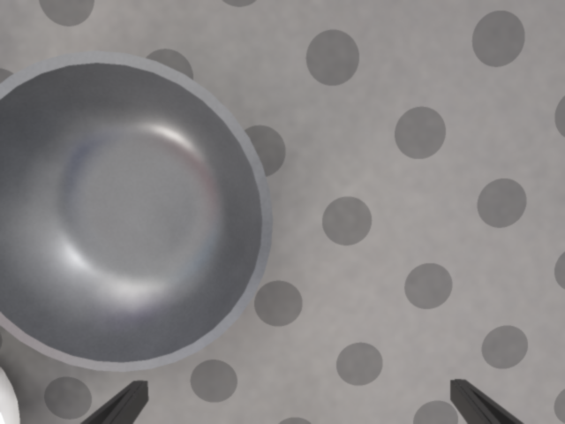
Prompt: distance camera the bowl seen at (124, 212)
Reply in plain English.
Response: The depth is 13.5 centimetres.

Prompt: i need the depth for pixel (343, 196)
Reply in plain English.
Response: About 14 centimetres.

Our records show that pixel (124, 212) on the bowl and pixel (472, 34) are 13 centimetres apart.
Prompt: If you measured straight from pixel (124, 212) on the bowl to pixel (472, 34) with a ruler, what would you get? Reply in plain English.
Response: 13 centimetres

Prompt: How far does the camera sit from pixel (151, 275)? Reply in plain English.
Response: That's 13.4 centimetres.

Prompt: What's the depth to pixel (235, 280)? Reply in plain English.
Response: 11.9 centimetres.

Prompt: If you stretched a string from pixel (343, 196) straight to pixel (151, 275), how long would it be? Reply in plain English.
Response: Straight line: 7.2 centimetres.

